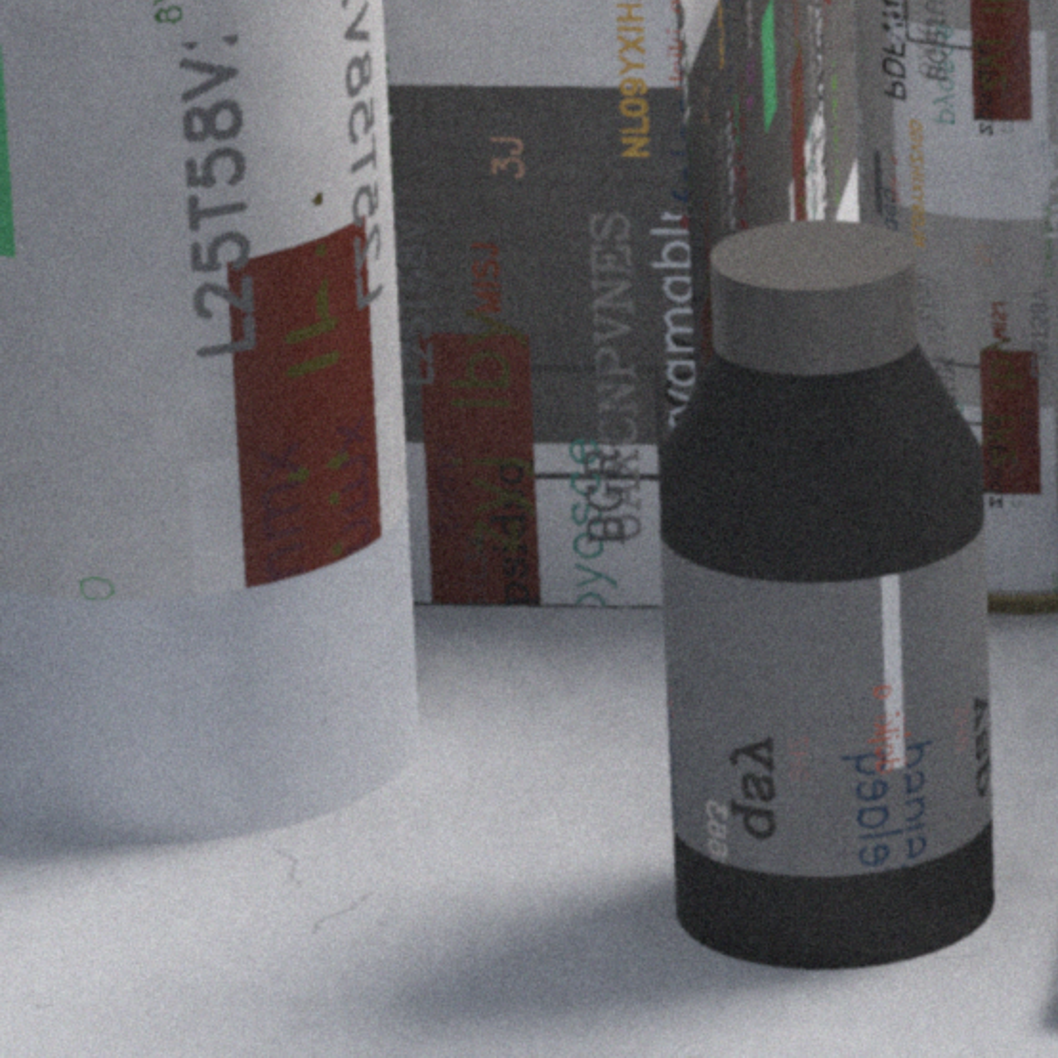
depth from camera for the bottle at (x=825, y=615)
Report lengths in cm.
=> 126
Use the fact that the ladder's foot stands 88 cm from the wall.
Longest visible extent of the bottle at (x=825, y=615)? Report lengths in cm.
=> 11
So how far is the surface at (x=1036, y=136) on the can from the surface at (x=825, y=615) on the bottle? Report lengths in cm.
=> 14
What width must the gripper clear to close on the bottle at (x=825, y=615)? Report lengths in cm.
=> 5
